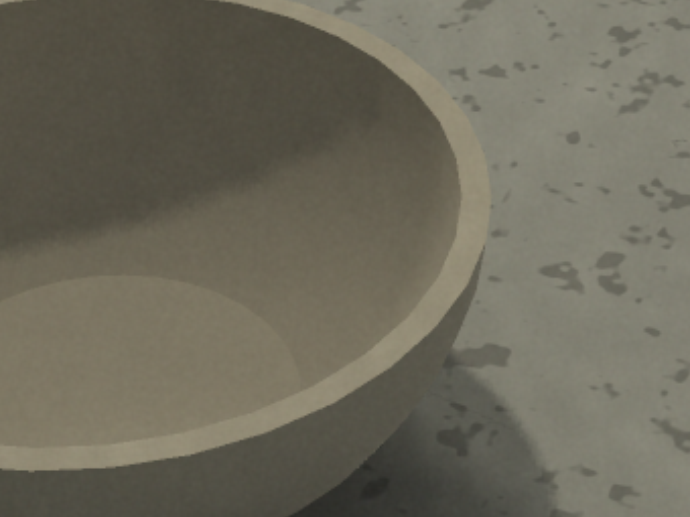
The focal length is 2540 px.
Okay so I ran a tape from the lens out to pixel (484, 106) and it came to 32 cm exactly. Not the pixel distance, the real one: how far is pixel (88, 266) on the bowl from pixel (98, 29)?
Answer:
Straight line: 2.7 cm.
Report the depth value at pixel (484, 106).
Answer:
You said it's 32 cm.
